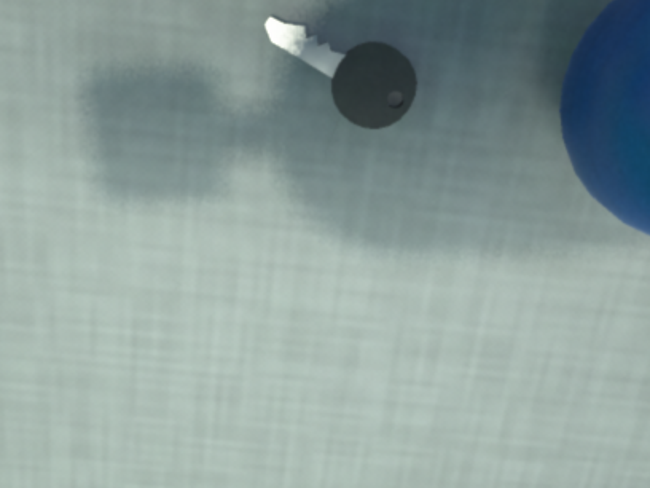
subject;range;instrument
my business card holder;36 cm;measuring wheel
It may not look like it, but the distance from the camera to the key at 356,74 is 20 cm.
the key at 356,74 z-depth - 20 cm.
